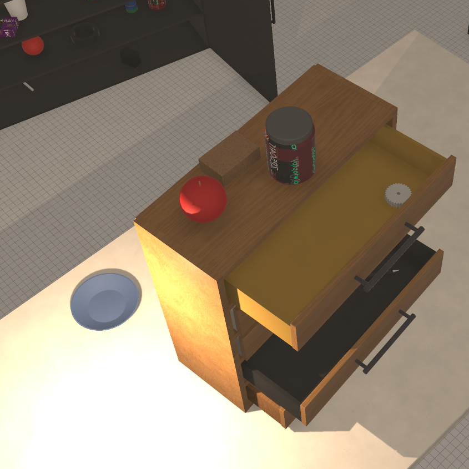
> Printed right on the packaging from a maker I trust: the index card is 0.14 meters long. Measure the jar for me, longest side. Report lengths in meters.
0.14
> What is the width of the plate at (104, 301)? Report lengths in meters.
0.15
